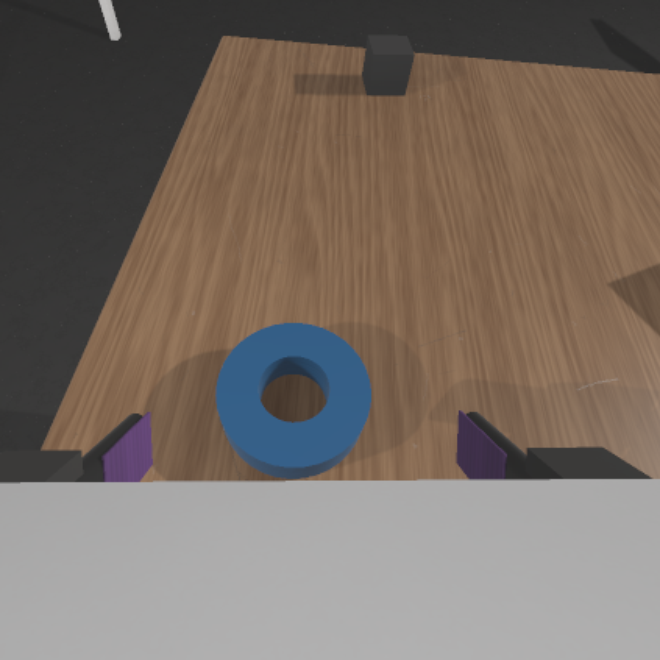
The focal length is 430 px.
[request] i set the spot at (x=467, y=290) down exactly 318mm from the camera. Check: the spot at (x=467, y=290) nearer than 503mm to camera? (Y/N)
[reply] Y
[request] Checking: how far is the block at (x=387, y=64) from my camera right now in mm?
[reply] 425mm
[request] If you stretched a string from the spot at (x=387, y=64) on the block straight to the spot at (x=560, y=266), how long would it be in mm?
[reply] 263mm
